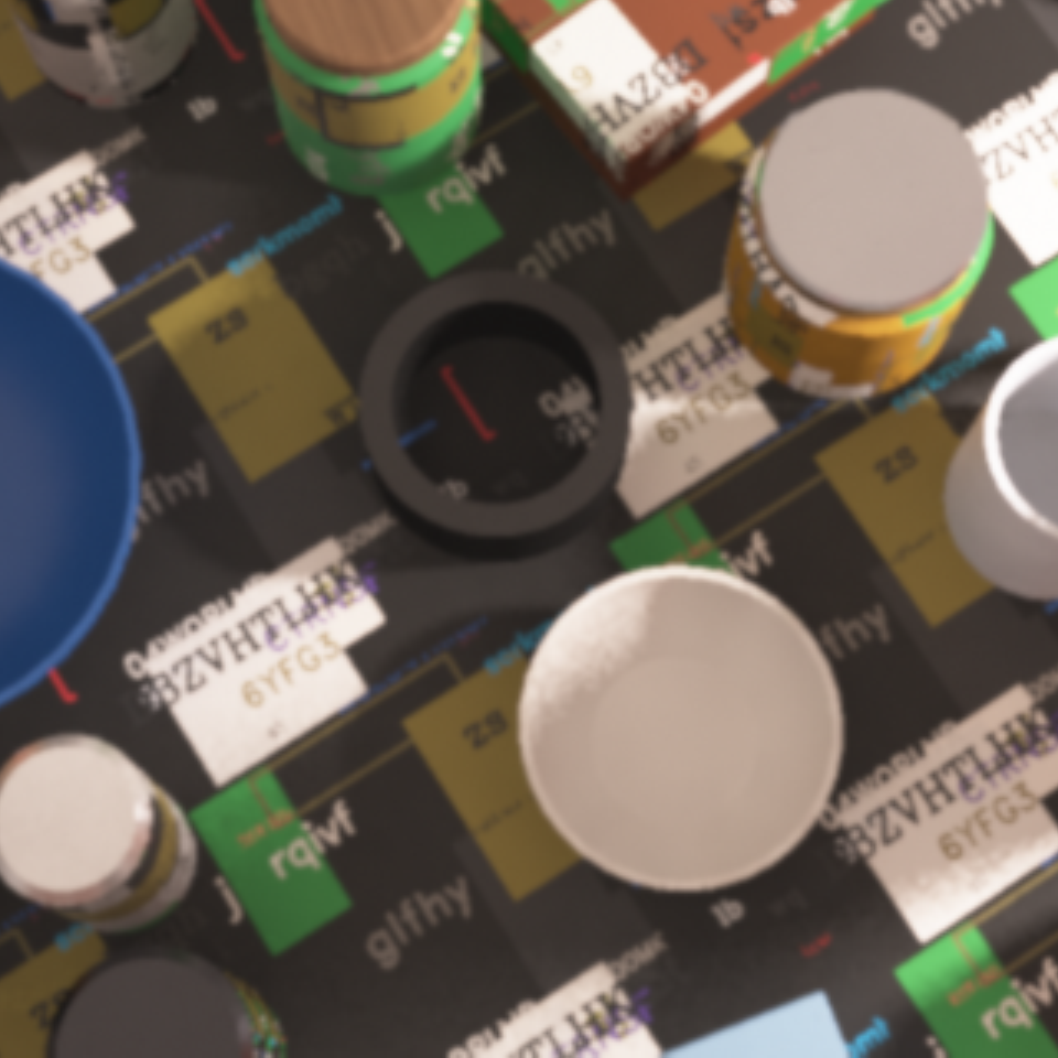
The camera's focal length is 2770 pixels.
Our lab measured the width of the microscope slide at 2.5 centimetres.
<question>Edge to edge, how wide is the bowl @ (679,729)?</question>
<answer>Approximately 11.2 centimetres.</answer>
